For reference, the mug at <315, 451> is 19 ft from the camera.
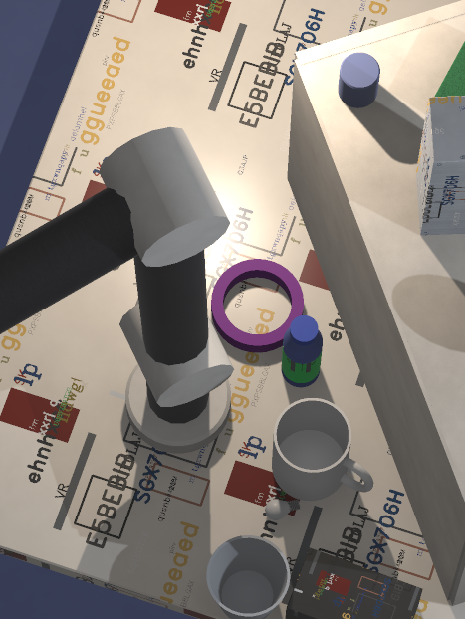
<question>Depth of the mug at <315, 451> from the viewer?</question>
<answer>19 ft</answer>
